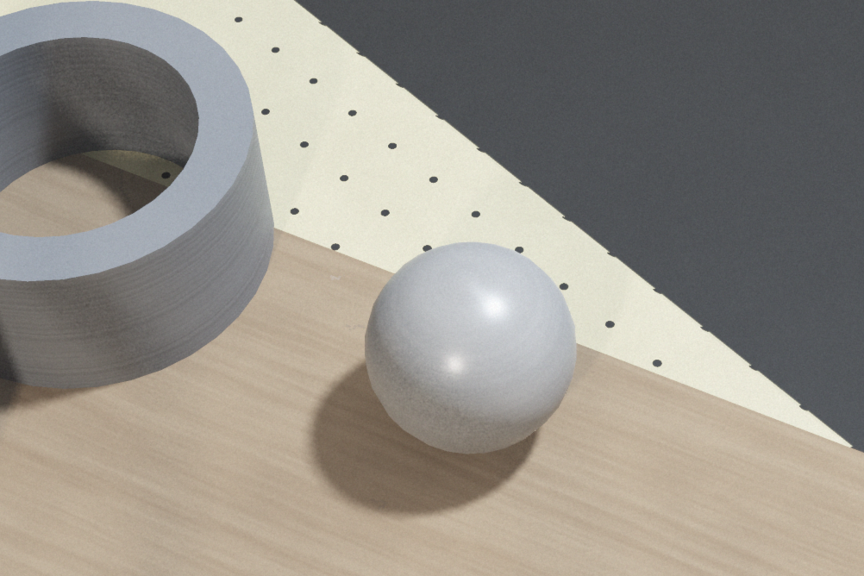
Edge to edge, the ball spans 5.5 centimeters.
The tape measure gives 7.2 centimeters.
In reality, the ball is 7.2 centimeters wide.
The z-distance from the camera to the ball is 69 centimeters.
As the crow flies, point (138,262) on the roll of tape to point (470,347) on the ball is 12.4 centimeters.
